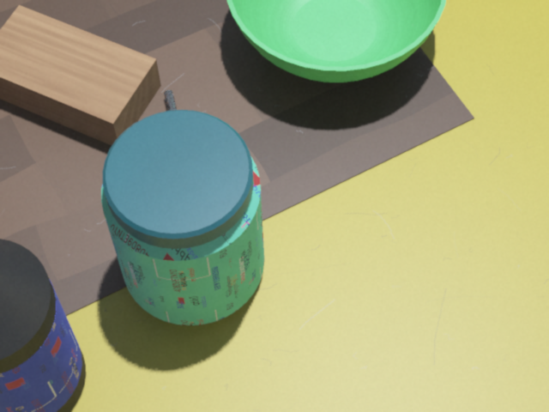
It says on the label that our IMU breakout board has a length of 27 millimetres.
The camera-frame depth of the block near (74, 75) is 707 millimetres.
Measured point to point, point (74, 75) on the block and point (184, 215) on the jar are 187 millimetres apart.
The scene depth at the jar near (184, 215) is 564 millimetres.
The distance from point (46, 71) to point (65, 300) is 151 millimetres.
